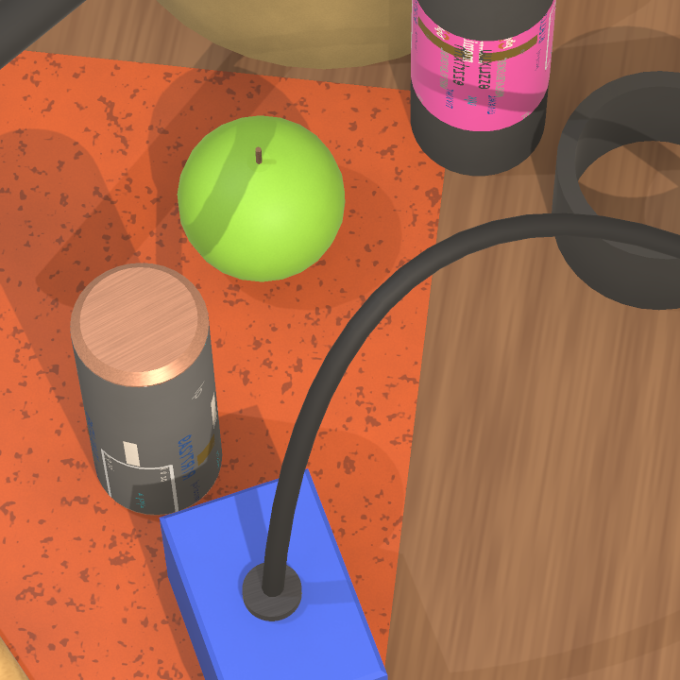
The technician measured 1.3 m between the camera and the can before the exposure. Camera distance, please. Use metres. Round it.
1.3 m.

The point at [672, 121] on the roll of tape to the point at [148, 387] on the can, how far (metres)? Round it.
0.3 m.

